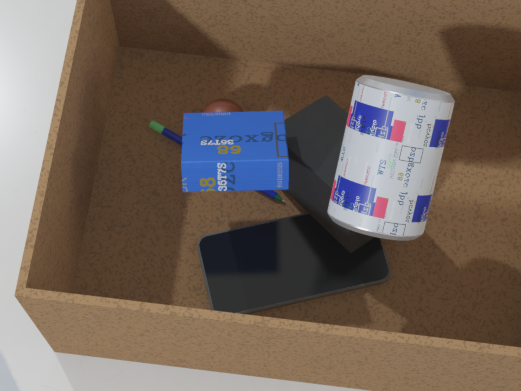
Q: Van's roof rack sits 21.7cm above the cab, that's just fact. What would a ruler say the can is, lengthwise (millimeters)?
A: 116
